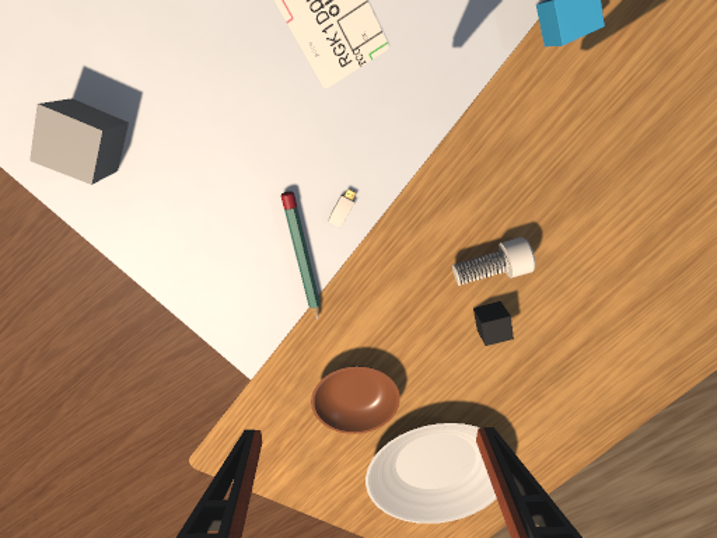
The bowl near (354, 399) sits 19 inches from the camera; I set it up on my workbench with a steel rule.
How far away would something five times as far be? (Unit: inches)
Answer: 95 inches
